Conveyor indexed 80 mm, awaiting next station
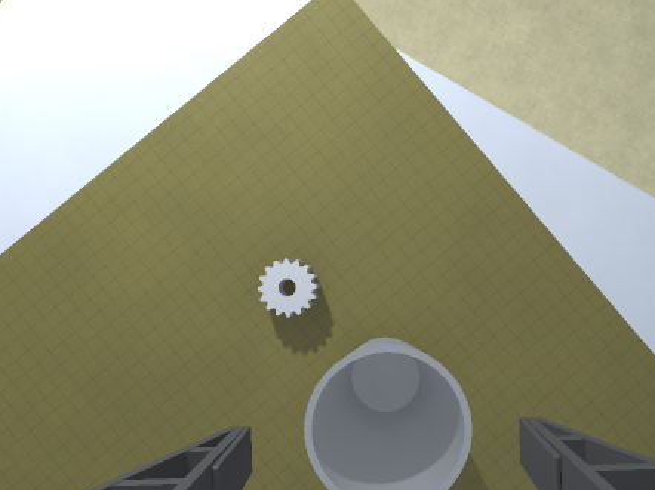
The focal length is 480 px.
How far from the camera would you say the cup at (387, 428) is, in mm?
about 259 mm
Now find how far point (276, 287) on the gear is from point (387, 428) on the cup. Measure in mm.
about 102 mm
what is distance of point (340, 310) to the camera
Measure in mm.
about 293 mm
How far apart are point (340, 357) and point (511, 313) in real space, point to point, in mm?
about 109 mm
